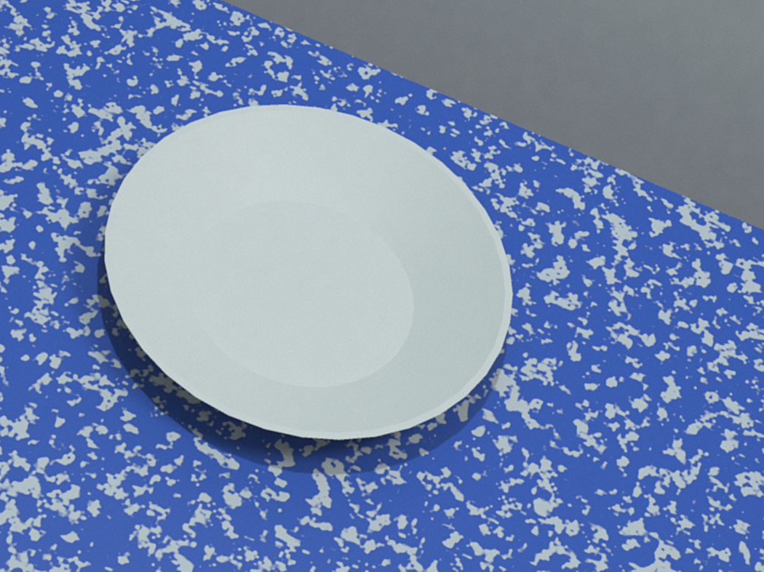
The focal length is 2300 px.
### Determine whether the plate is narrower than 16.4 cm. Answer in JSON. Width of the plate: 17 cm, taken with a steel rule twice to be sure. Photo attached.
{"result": false}

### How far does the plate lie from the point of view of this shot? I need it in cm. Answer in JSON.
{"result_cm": 96.9}

